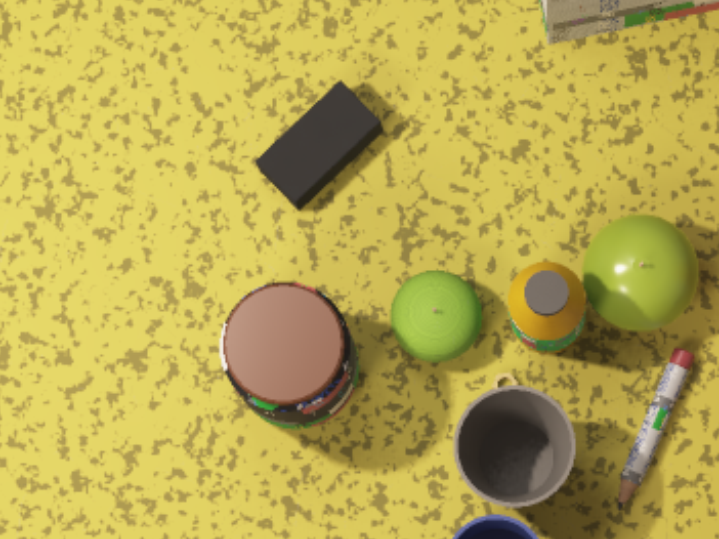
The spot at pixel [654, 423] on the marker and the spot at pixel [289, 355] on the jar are 0.3 meters apart.
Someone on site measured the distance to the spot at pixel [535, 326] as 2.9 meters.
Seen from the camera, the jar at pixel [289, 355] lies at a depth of 2.9 meters.
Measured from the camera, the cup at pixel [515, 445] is 3 meters away.
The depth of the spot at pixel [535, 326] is 2.9 meters.
